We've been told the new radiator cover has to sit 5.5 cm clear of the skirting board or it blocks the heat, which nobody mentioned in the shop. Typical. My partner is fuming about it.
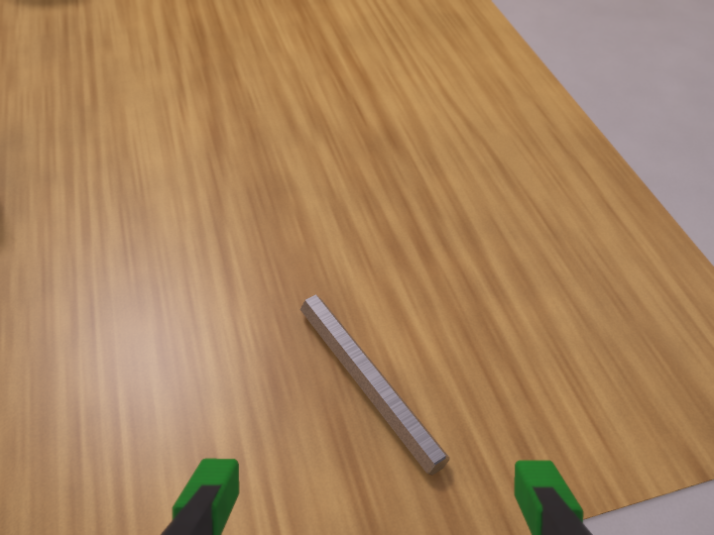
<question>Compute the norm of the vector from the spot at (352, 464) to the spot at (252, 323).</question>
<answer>I'd say 6.2 cm.</answer>
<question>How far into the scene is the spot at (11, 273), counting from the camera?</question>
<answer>The camera is 25.6 cm from the spot at (11, 273).</answer>
